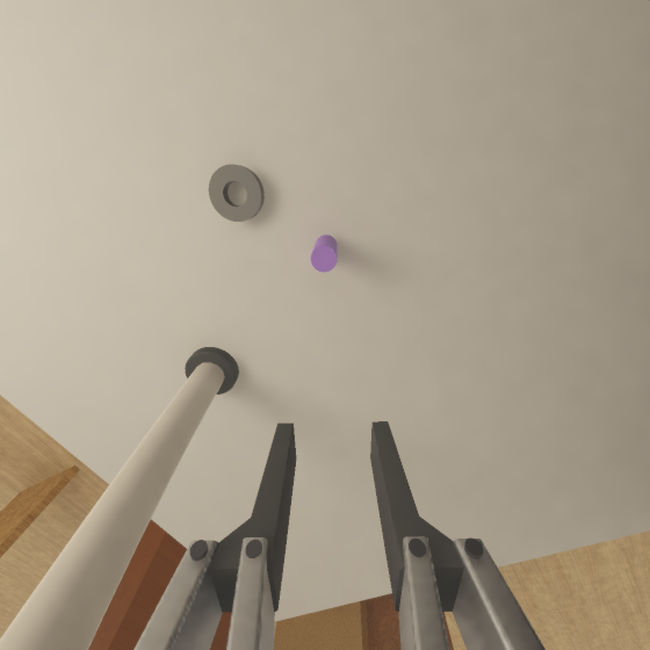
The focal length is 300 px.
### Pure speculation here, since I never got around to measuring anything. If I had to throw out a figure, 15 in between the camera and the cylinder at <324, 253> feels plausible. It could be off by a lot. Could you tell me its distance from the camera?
The scene depth at the cylinder at <324, 253> is 14.4 in.

